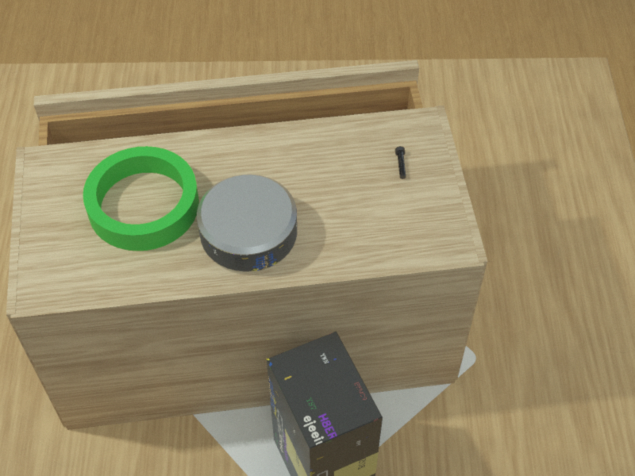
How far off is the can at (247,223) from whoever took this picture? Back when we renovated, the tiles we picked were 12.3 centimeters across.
Looks like 81.4 centimeters.
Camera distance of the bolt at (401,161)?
Somewhere near 88.8 centimeters.
